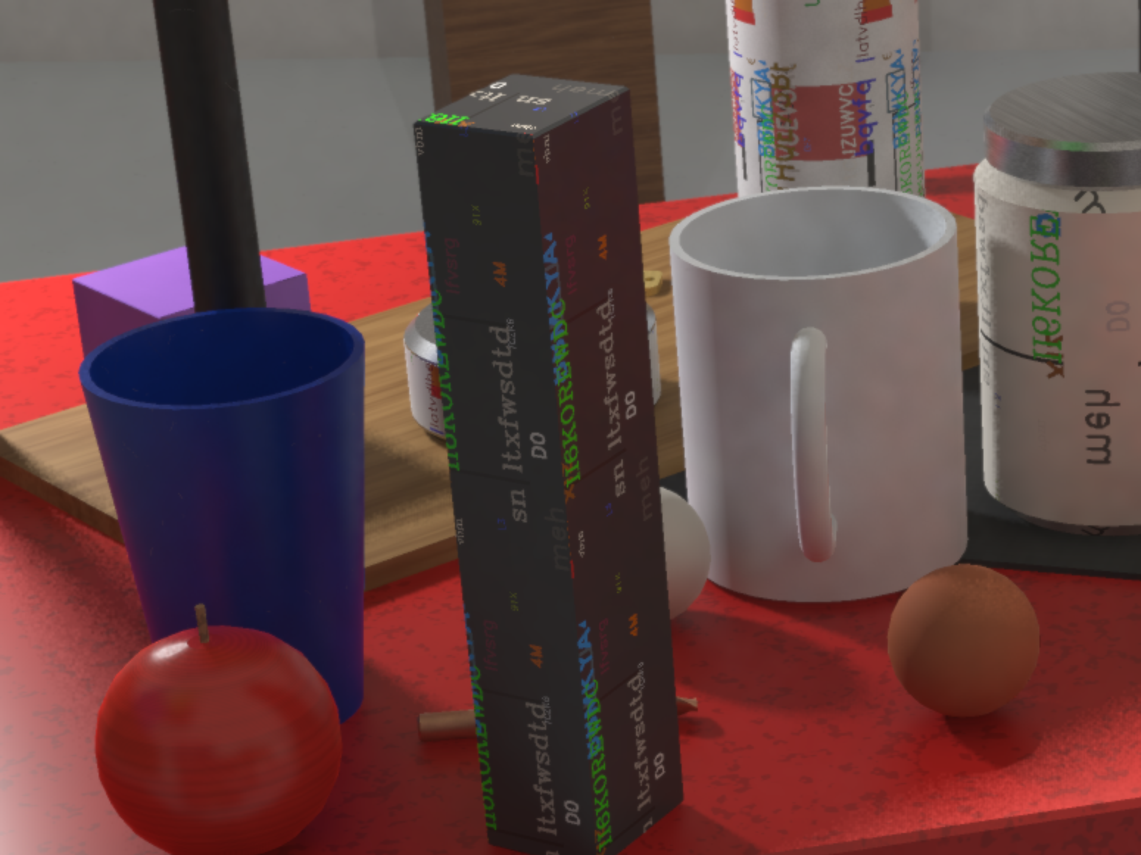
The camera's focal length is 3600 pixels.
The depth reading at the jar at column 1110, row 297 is 108 centimetres.
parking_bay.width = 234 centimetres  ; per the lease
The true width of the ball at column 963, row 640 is 4 centimetres.
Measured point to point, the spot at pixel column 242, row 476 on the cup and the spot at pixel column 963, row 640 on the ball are 20 centimetres apart.
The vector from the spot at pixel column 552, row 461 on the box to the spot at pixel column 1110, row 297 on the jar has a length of 25 centimetres.
